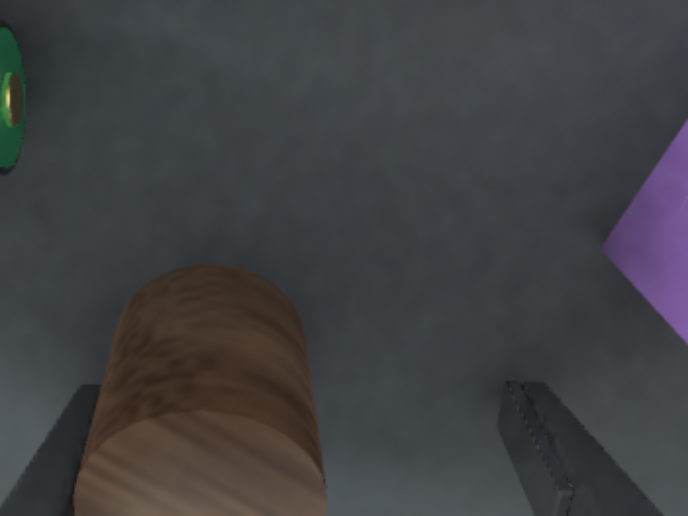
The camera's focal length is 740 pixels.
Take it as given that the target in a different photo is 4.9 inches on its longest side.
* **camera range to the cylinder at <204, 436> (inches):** 3.7
